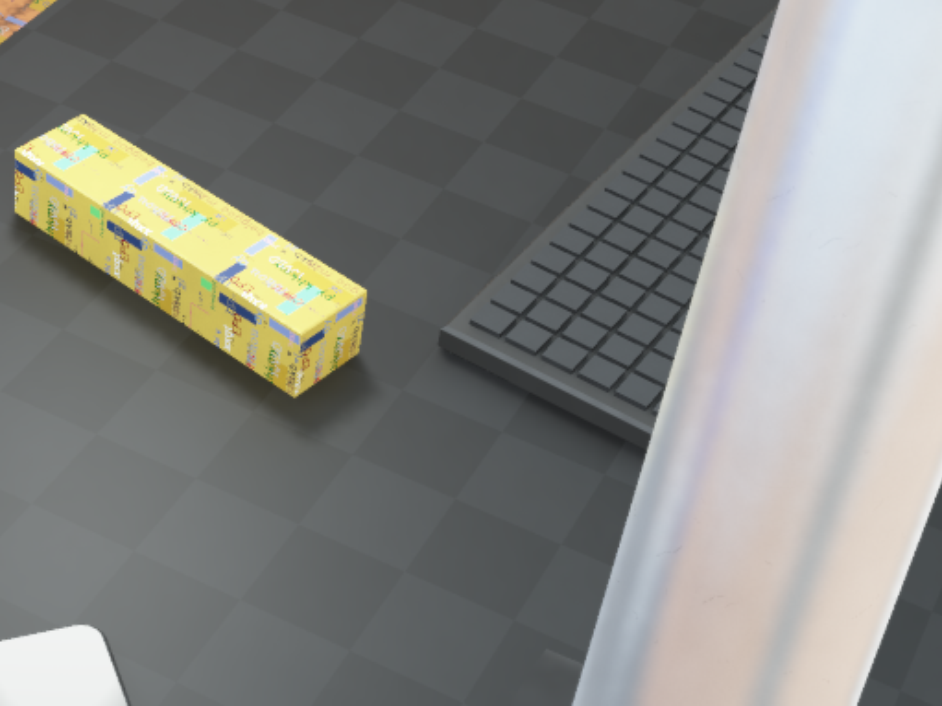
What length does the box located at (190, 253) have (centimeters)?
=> 18.7 cm.
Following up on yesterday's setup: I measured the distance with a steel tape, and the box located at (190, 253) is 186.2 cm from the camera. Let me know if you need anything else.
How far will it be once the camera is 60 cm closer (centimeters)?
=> 126.2 cm.
